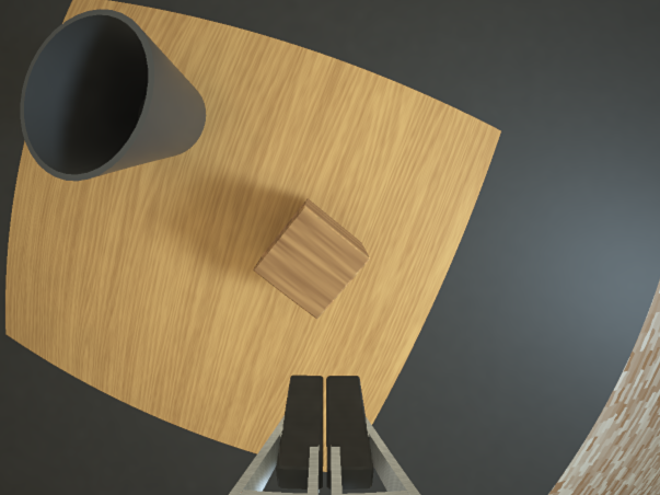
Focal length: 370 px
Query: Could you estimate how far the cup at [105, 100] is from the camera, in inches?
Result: roughly 7.8 inches
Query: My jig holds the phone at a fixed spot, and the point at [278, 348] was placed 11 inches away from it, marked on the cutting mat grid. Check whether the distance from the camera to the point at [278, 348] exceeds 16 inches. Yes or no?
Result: no
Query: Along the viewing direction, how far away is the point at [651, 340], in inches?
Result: roughly 45 inches
